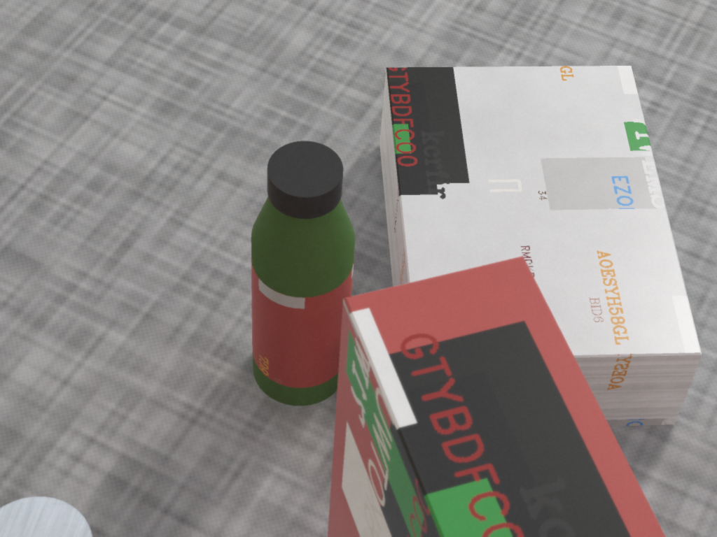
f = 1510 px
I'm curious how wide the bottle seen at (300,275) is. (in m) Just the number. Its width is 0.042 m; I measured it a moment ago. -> 0.042
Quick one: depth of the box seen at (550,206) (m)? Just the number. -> 0.692
